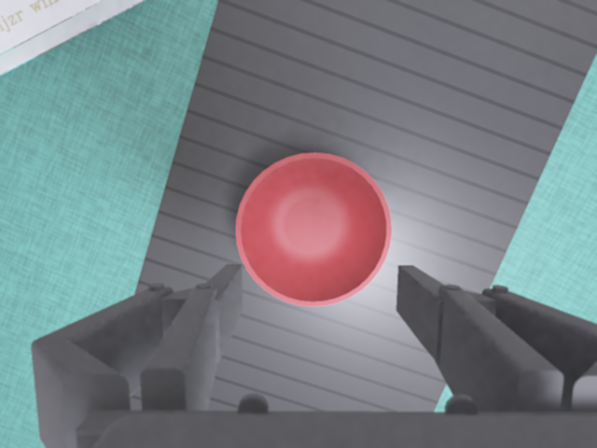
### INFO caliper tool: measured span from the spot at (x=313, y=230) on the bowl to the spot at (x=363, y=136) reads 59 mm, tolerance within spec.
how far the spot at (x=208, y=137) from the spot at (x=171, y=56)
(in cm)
4.7

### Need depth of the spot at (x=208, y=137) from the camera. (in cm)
19.3

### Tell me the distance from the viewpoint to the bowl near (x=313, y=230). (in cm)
19.7

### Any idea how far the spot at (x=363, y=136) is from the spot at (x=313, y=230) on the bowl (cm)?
5.9

